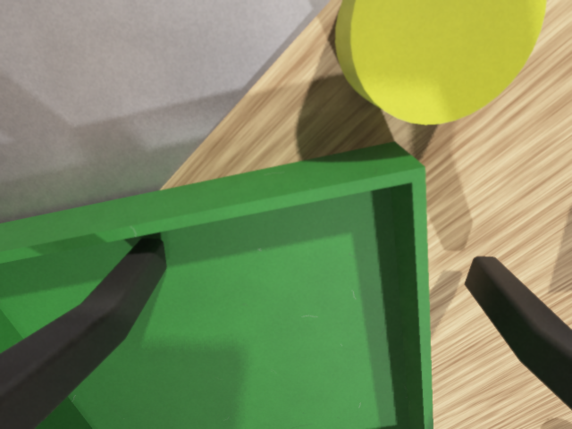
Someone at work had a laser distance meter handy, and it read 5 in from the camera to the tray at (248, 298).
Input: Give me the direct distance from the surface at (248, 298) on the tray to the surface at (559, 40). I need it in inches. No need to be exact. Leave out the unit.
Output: 5
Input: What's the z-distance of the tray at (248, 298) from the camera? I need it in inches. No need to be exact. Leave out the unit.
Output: 5
